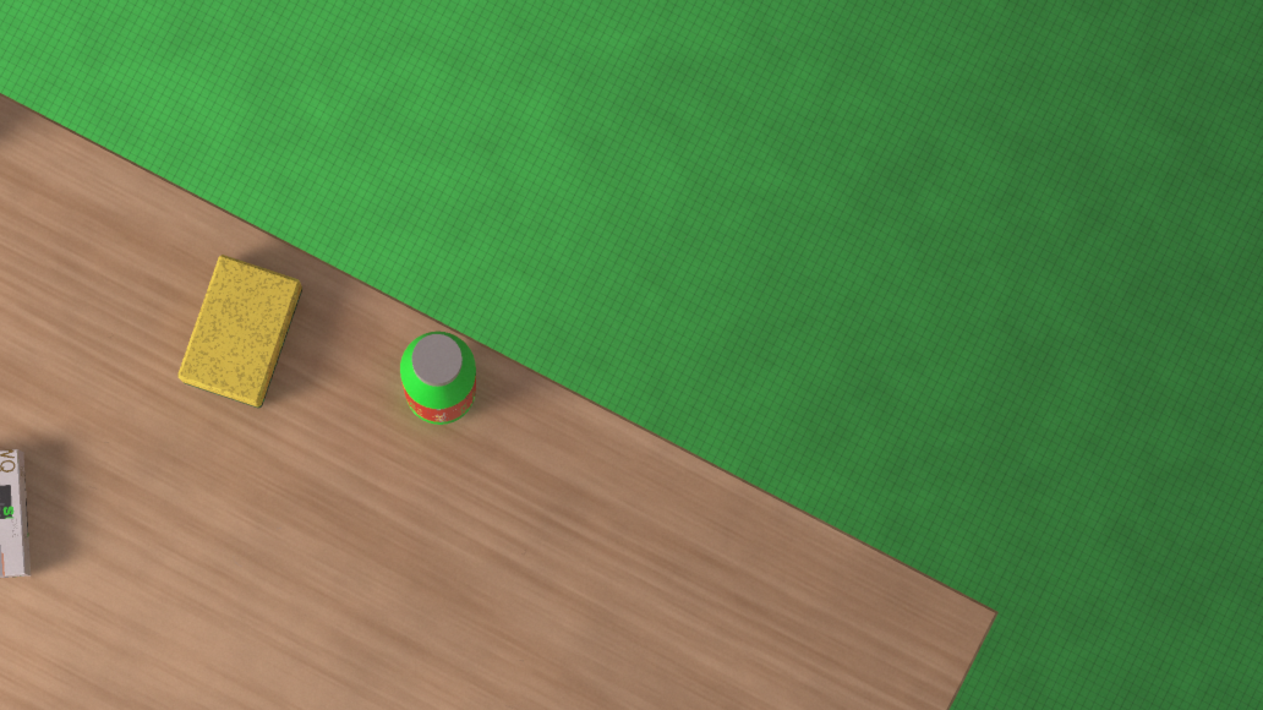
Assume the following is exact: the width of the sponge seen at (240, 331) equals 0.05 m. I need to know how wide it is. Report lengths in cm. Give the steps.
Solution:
Real size ≈ 5.0 cm (given)
Answer: 5.0 cm
